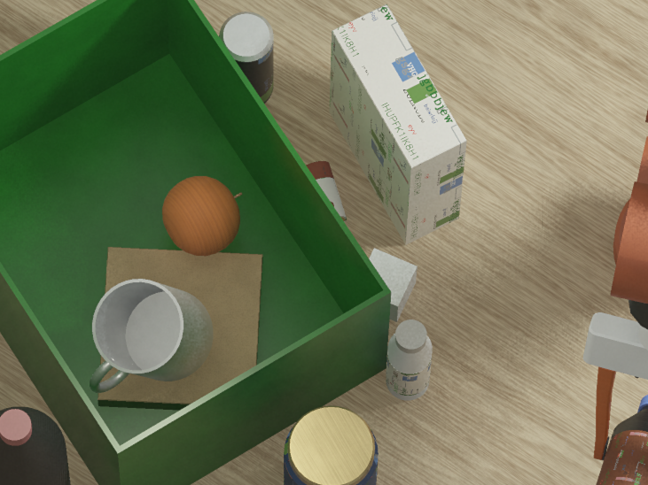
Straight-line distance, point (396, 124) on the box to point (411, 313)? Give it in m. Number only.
0.24
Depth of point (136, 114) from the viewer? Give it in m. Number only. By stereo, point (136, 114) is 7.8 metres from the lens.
7.8
